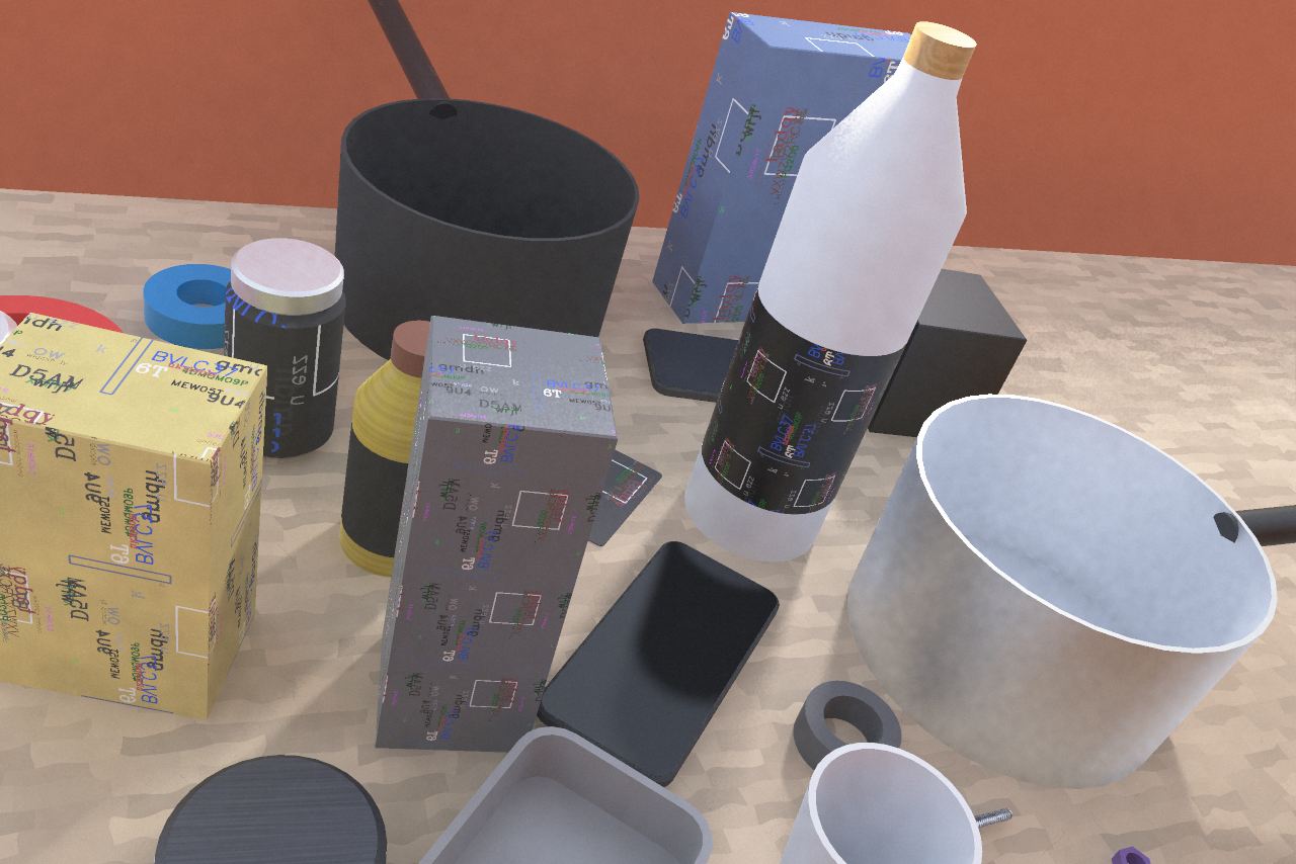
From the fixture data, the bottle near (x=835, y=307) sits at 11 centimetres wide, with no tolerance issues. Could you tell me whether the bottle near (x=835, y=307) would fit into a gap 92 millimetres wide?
No
